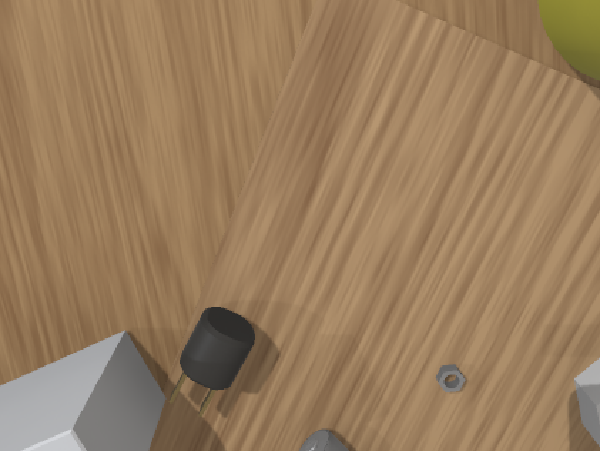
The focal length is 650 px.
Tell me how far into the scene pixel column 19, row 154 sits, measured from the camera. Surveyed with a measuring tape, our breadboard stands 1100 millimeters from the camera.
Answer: 239 millimeters
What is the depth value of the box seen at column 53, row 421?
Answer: 206 millimeters
